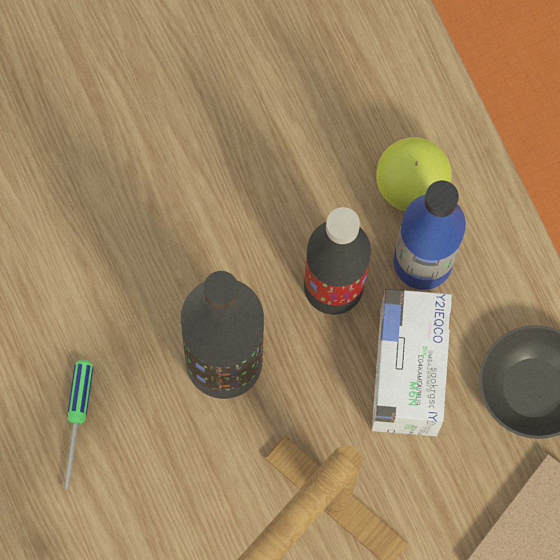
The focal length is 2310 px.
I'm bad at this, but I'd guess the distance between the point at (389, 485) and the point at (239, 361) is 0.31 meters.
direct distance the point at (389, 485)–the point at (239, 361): 0.23 meters
